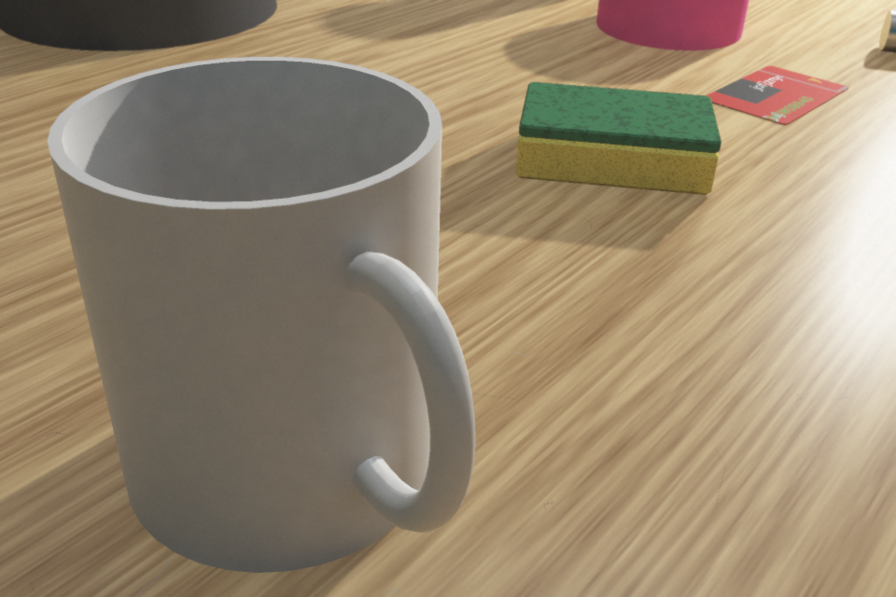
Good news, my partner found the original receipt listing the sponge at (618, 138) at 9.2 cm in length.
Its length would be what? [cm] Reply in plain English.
The true length of the sponge at (618, 138), not its pixel size, is 9.2 cm.
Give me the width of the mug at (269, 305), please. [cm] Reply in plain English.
The true width of the mug at (269, 305) is 8.5 cm.
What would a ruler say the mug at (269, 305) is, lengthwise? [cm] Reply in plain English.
The longest visible dimension of the mug at (269, 305) is 14 cm.
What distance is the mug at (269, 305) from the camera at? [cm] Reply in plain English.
The camera sees the mug at (269, 305) at a depth of 19.7 cm.
